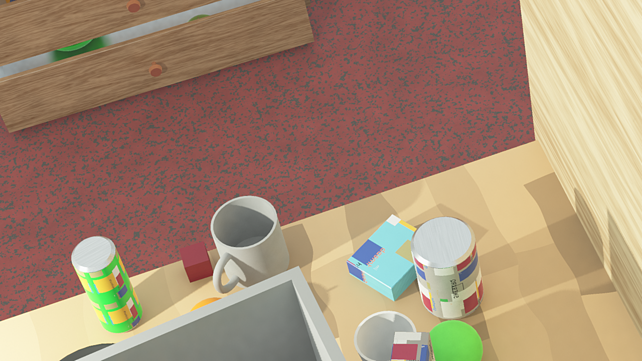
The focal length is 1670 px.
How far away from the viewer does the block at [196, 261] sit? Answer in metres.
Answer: 2.04 m
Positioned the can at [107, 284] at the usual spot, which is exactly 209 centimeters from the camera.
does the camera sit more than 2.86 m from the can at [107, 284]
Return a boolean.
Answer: false
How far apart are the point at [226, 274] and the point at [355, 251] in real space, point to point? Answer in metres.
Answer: 0.18 m
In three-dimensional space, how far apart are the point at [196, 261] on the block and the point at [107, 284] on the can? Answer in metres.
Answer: 0.14 m
